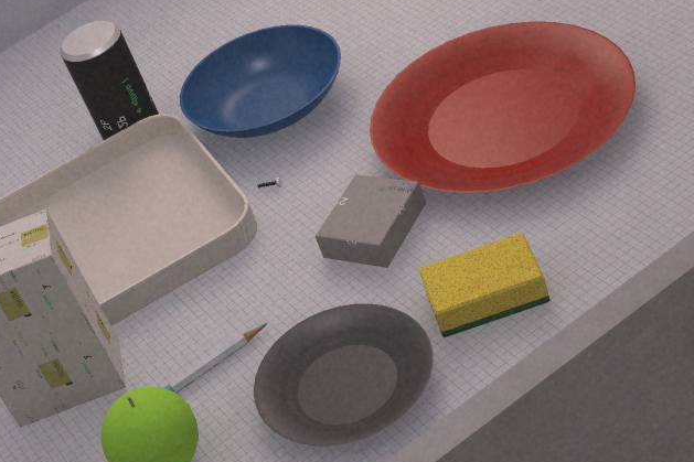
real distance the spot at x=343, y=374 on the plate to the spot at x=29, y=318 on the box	260 mm
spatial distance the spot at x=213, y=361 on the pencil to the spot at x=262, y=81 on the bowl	400 mm
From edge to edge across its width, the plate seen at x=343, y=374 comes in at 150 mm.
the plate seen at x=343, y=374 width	150 mm
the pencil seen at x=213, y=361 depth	1220 mm
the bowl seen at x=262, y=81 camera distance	1524 mm
